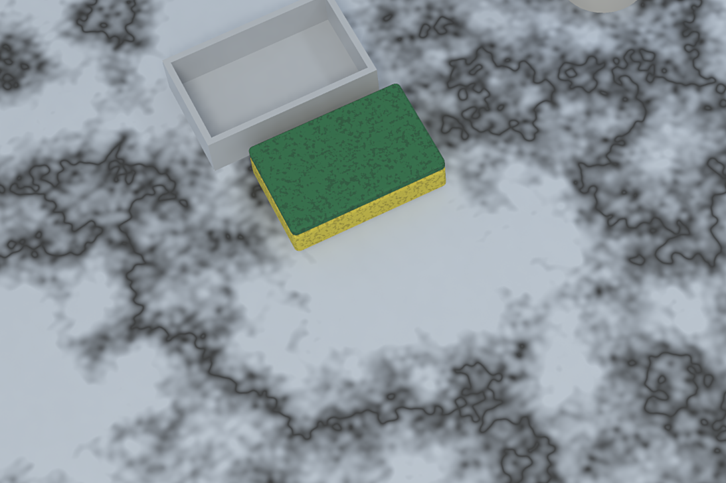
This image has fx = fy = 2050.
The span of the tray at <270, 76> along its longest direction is 10.2 cm.
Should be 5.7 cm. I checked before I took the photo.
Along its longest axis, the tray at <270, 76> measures 5.7 cm.
